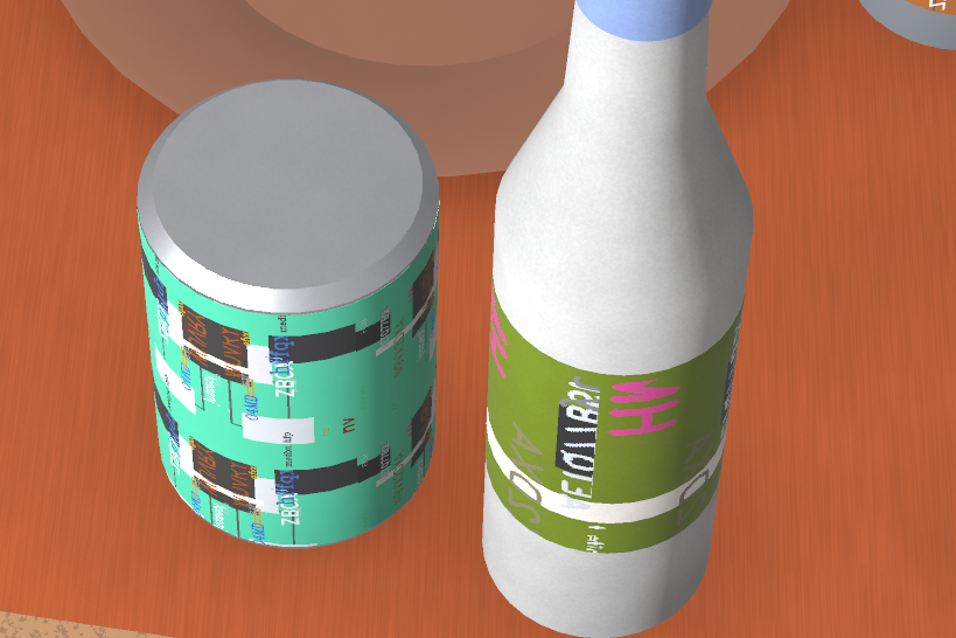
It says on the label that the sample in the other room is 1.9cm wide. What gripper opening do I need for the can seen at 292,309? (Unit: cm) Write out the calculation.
Depth: about 86.7 cm
Endpoints: (147, 313), (437, 313)
Apparent span = 437 - 147 = 290 px
Focal length: about 3480 px
Physical span = depth * apparent span / focal length = 86.7 * 290 / 3480 = 7.2 cm
